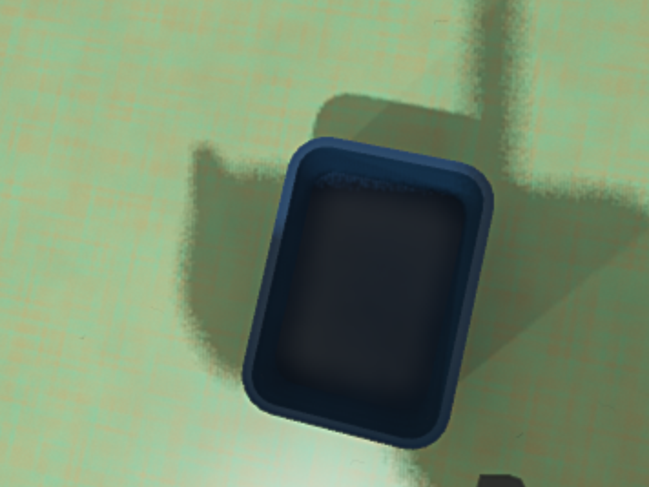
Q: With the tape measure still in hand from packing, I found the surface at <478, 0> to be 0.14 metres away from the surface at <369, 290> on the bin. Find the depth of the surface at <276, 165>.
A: 0.336 metres
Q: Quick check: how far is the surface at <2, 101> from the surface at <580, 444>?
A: 0.308 metres
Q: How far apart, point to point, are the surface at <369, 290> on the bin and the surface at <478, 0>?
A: 0.14 metres
